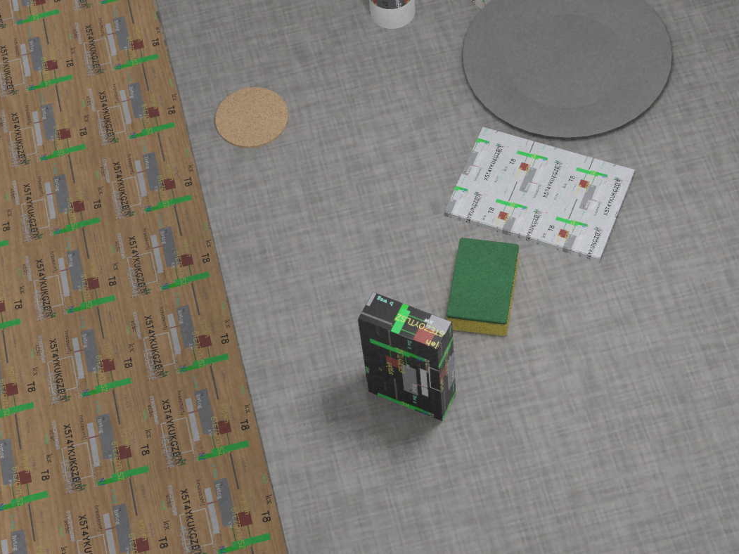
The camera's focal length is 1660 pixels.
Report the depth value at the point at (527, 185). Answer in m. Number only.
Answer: 2.05
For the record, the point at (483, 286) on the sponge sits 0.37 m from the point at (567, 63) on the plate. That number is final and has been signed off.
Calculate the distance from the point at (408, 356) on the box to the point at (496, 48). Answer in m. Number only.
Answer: 0.54
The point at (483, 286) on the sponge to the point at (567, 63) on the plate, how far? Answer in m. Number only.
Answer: 0.37
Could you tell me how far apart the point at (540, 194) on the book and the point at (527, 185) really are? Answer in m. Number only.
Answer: 0.02
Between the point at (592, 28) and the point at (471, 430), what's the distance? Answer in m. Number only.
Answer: 0.6
